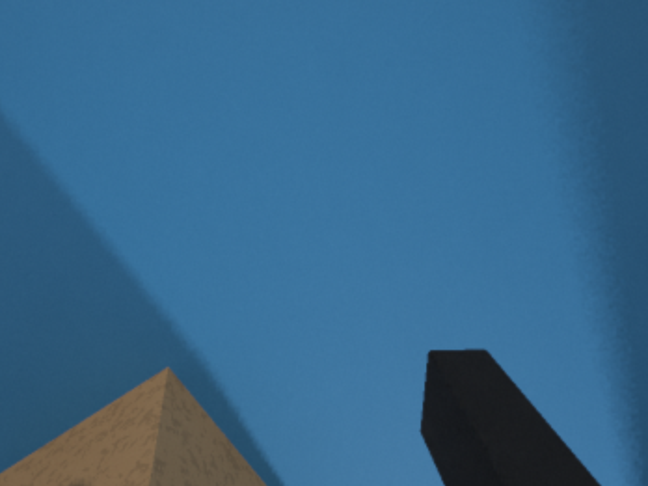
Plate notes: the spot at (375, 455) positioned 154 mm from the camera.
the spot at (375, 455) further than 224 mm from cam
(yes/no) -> no
